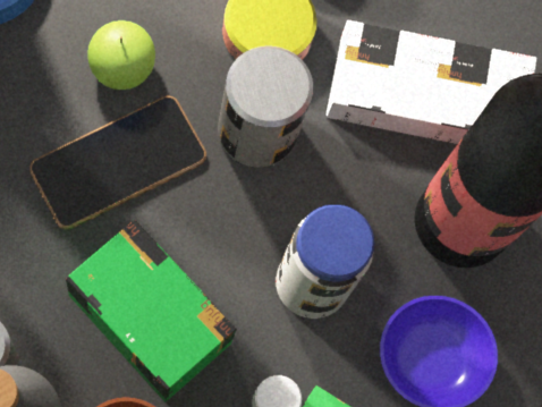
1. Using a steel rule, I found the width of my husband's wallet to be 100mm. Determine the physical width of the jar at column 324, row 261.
63mm
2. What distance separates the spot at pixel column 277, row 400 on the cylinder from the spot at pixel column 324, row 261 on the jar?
148mm
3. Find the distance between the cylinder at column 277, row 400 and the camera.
1076mm
